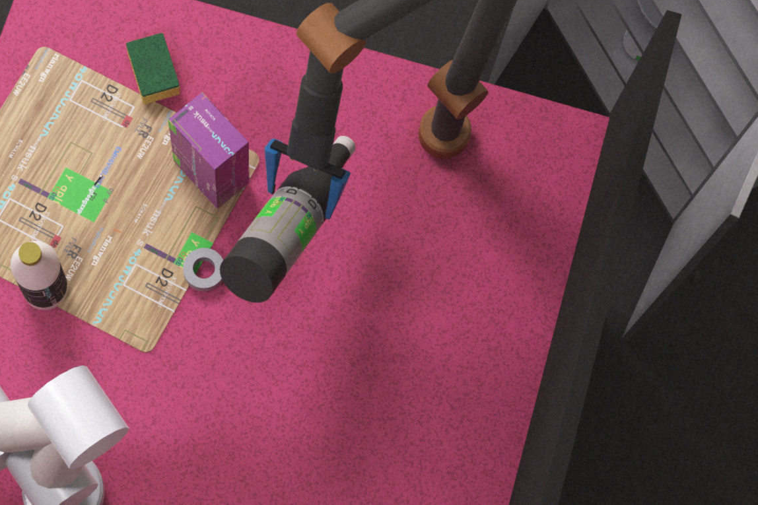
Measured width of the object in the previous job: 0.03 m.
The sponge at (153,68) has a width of 0.06 m.
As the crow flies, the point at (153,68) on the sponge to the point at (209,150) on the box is 0.24 m.
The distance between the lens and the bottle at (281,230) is 2.2 m.
